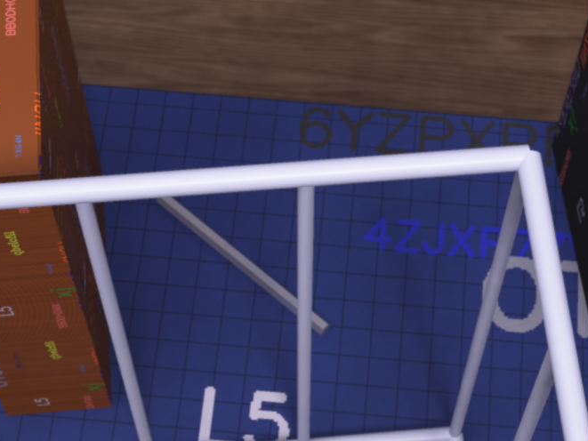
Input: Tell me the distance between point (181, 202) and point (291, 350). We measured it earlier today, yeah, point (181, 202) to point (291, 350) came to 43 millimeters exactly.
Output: That's given as 43 millimeters.
